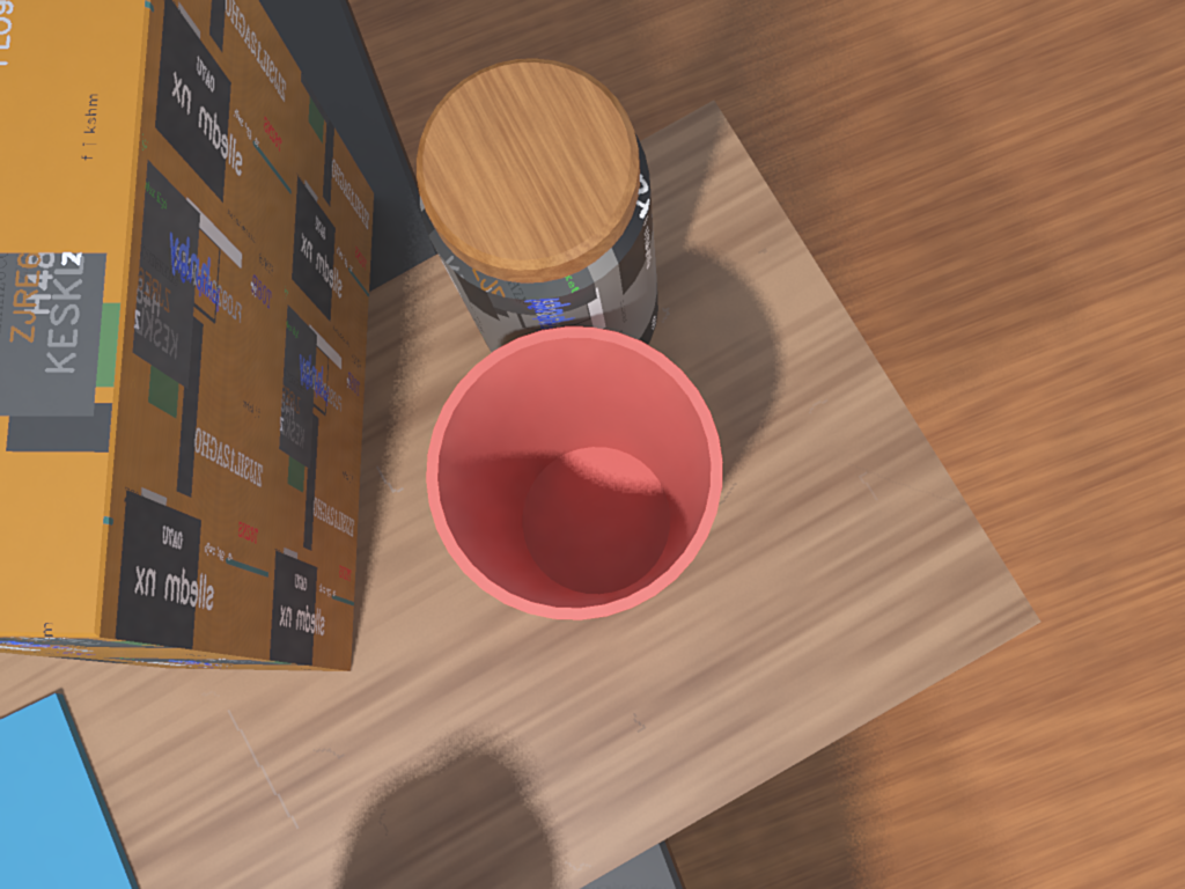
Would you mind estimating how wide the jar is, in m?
0.06 meters
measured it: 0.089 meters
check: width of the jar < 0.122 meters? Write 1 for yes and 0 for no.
1
